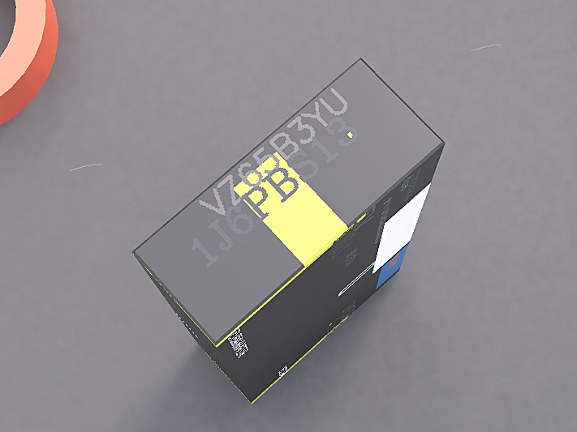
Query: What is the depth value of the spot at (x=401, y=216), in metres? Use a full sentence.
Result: Measured from the camera, the spot at (x=401, y=216) is 0.356 m away.
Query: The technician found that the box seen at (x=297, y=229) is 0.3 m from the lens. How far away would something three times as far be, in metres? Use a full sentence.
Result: Going by the figure you gave, it's 0.9 m.
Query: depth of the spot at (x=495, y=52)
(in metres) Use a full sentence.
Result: The depth at the spot at (x=495, y=52) is 0.501 m.
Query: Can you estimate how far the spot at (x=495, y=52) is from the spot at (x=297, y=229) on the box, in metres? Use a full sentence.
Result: The 3D distance between the spot at (x=297, y=229) on the box and the spot at (x=495, y=52) comes to 0.238 m.
